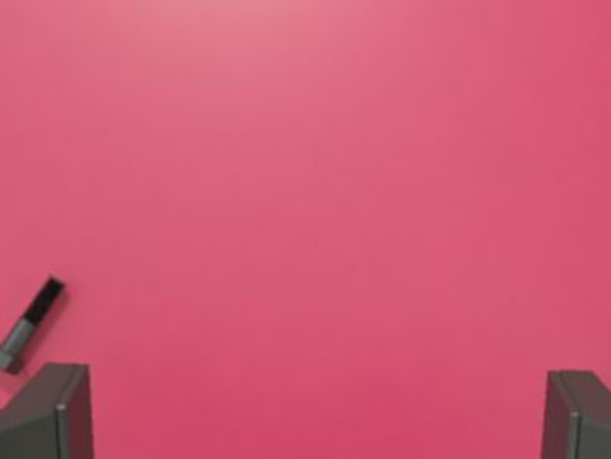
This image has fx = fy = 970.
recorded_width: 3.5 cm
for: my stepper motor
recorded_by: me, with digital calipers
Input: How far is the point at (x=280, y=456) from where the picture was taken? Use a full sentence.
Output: The camera sees the point at (x=280, y=456) at a depth of 21.5 cm.
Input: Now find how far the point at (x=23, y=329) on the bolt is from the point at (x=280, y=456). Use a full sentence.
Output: Between the point at (x=23, y=329) on the bolt and the point at (x=280, y=456), the distance is 6.2 cm.
